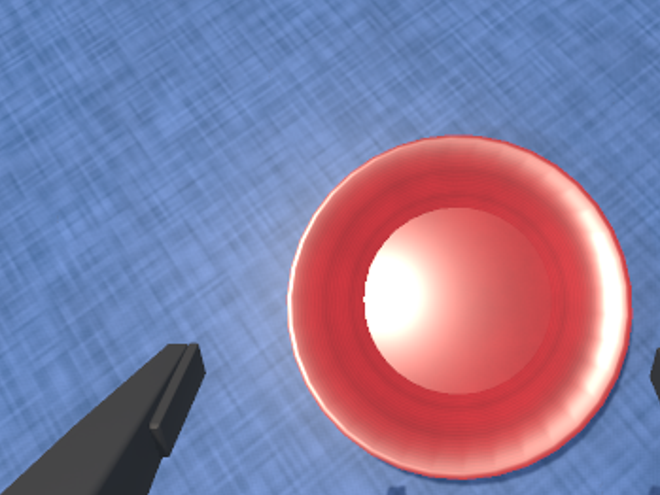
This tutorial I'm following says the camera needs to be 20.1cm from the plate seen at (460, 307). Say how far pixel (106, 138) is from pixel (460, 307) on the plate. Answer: About 24.8cm.
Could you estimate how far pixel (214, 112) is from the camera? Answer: About 39.5cm.
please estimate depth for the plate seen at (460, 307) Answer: About 32.7cm.
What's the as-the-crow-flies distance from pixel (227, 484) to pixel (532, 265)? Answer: About 19.9cm.
